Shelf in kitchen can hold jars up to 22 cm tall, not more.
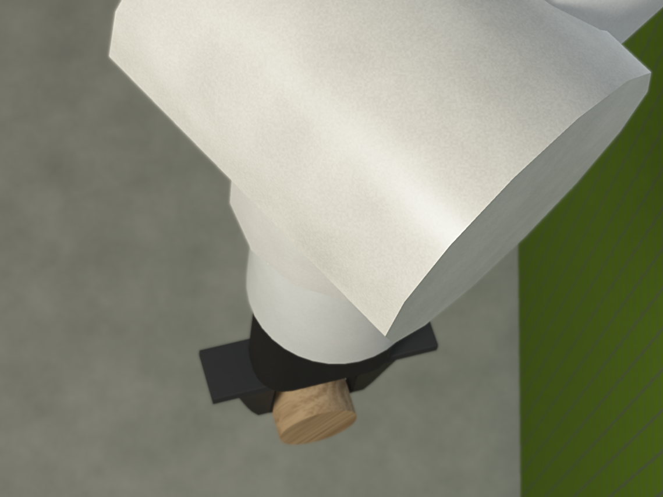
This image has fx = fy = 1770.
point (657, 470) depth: 111.7 cm.
